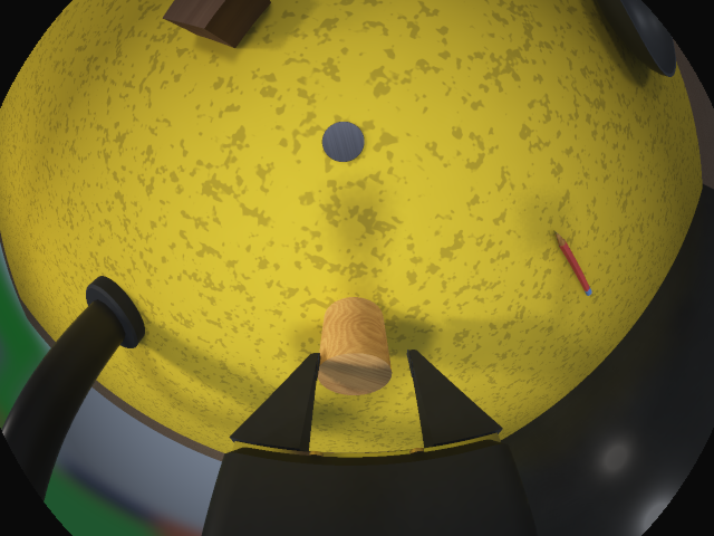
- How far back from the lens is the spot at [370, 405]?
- 0.248 m
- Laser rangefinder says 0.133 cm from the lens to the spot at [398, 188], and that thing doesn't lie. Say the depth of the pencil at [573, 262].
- 0.152 m
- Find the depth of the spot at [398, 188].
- 0.133 cm can't be right. It looks like about 0.133 m.
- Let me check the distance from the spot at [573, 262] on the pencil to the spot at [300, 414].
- 0.231 m
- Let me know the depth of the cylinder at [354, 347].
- 0.129 m
